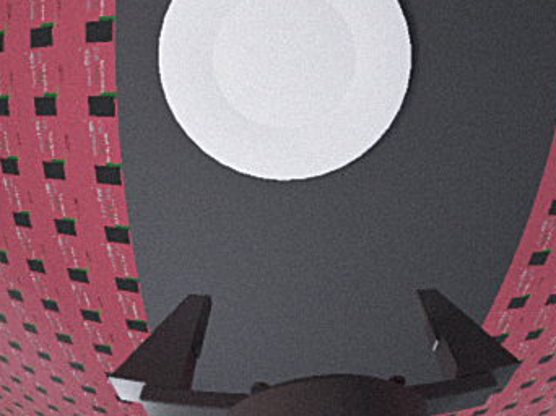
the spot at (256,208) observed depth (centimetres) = 41.2
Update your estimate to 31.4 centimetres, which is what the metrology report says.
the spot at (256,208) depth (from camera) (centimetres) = 31.4
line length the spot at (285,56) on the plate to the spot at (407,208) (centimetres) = 16.8
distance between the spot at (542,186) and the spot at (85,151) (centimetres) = 157.7
